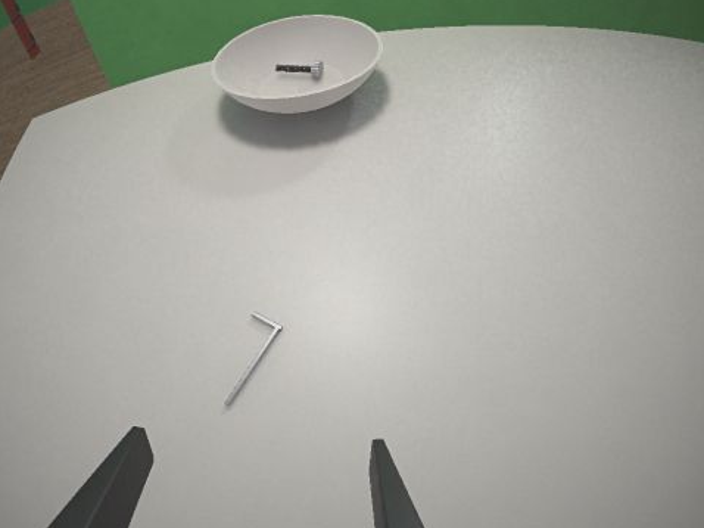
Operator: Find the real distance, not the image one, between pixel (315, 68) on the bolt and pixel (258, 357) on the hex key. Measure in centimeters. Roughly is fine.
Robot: approximately 21 cm
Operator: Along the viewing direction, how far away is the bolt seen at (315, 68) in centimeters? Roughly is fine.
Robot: approximately 28 cm
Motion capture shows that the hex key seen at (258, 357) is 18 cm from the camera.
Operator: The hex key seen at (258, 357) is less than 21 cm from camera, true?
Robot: yes
